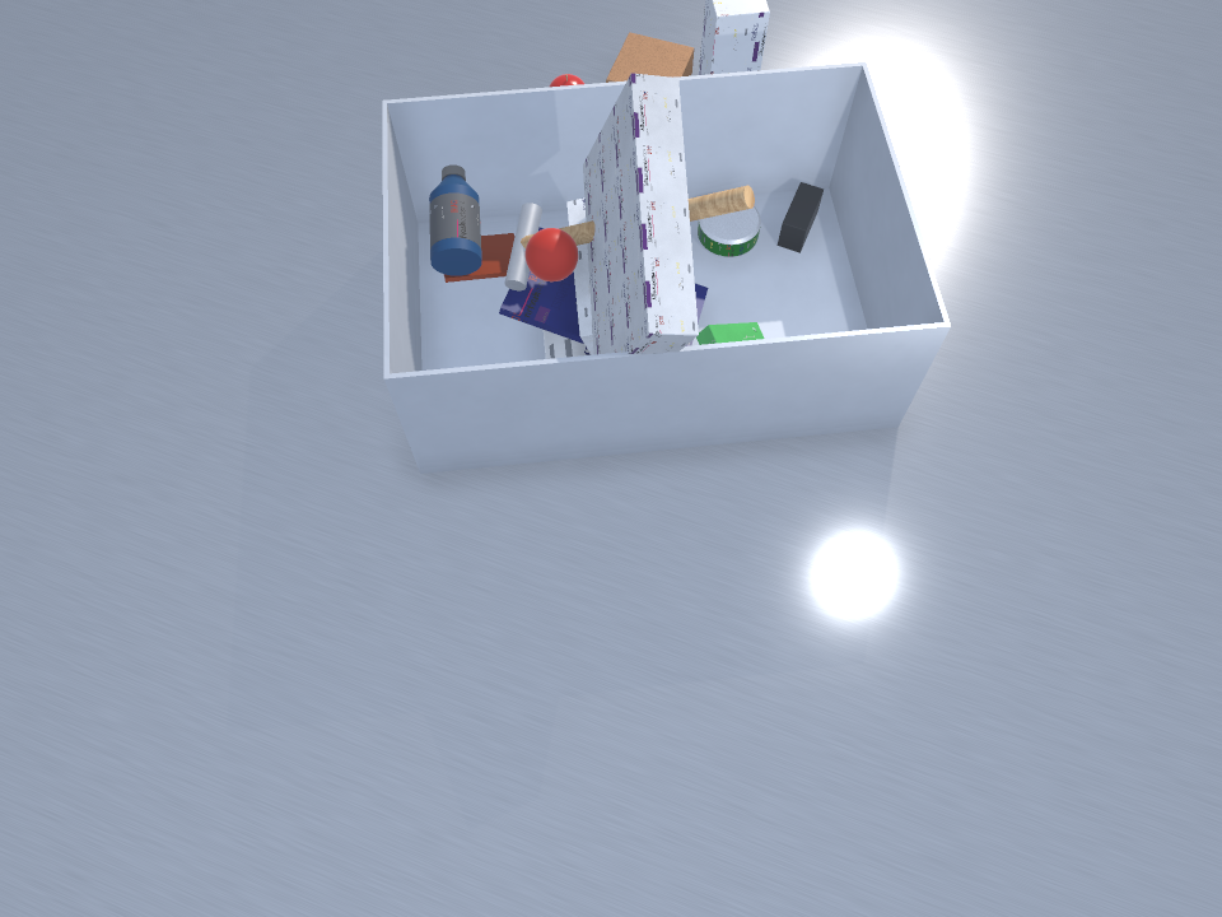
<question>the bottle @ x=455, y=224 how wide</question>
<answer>Approx. 5.8 centimetres</answer>
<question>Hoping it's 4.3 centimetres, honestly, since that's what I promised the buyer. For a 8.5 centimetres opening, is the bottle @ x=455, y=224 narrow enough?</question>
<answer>Yes</answer>
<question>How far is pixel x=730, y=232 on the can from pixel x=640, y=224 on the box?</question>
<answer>Approx. 38.1 centimetres</answer>
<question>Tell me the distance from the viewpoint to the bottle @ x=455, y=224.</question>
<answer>Approx. 119.8 centimetres</answer>
